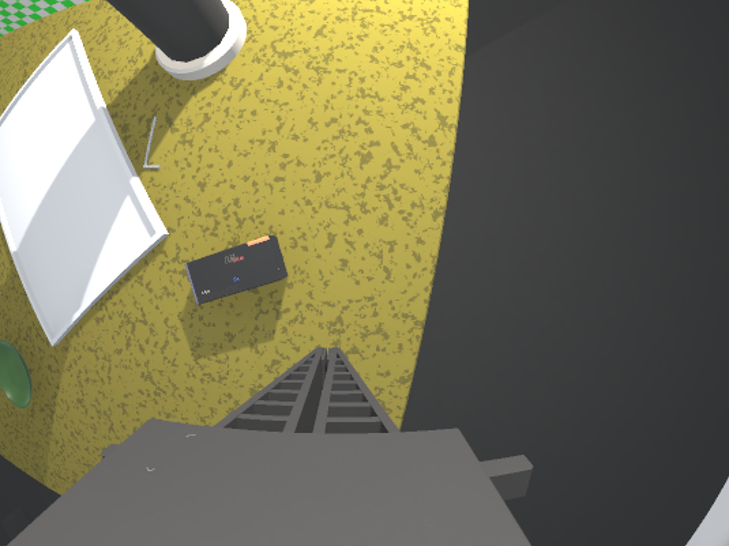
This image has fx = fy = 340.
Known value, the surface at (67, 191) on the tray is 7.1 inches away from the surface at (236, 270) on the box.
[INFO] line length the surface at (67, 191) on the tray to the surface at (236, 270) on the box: 7.1 inches
